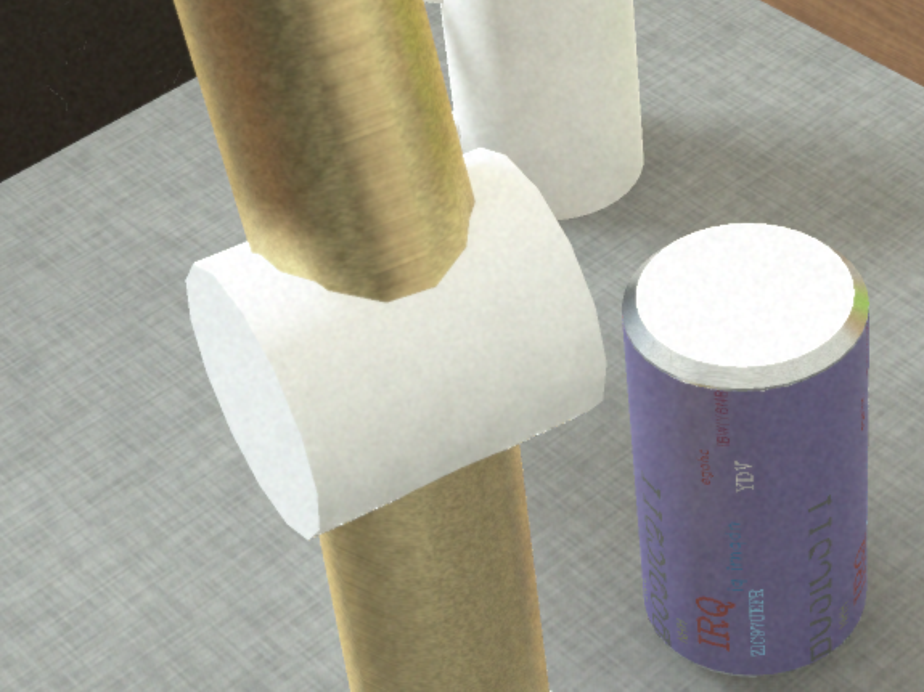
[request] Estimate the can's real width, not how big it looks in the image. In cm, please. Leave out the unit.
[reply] 6.4
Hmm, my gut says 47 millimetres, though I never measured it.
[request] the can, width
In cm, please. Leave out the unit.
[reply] 6.4
